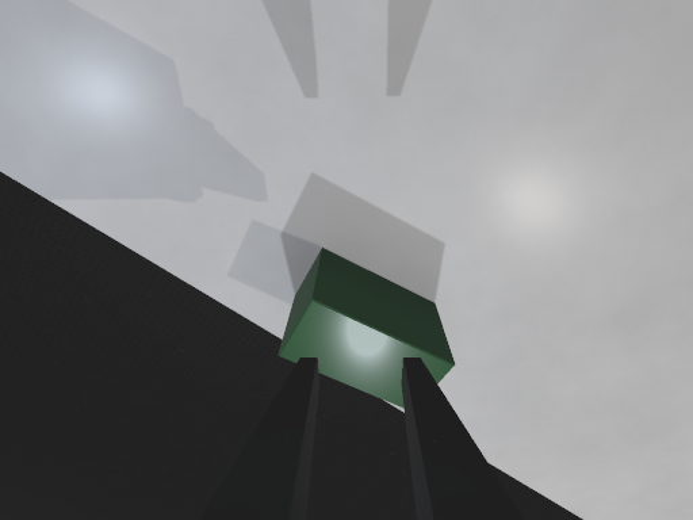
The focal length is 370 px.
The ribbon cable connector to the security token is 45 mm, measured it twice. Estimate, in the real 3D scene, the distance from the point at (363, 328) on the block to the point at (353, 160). 90 mm
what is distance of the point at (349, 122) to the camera 193 mm
